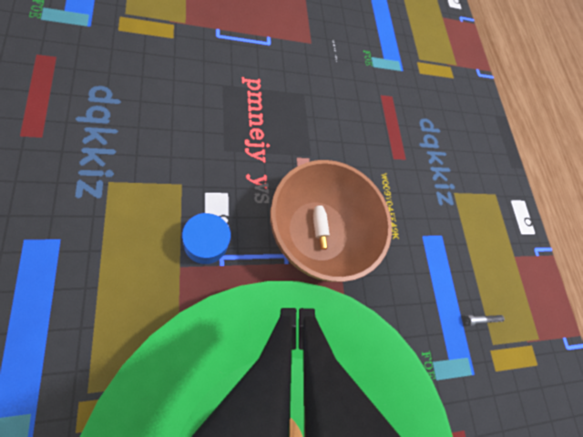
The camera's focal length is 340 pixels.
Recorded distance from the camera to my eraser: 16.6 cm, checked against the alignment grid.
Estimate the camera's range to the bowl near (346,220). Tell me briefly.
About 29.1 cm from the camera.
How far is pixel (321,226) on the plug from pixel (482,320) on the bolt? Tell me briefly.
16.5 cm
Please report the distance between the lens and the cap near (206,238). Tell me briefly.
23.8 cm.
